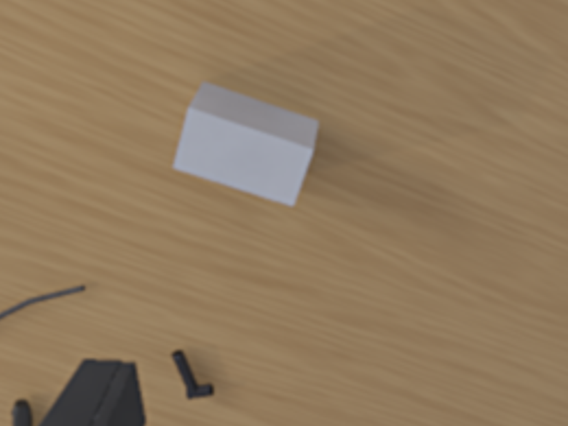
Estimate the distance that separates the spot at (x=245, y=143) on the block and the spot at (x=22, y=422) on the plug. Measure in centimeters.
about 25 cm

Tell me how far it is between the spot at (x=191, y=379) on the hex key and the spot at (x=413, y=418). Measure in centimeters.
about 14 cm

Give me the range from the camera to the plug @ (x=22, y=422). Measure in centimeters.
about 49 cm

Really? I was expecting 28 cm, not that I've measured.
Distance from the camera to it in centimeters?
about 49 cm

